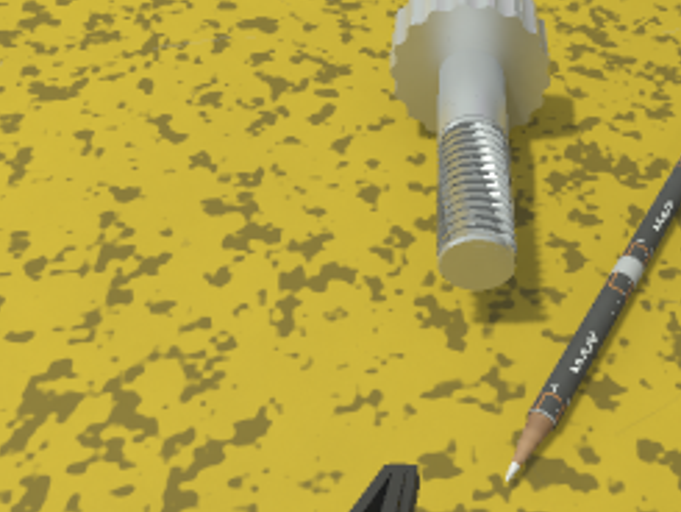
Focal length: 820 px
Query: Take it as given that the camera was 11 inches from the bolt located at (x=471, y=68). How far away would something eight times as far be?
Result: 88 inches
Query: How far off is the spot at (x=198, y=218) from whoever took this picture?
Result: About 11.8 inches
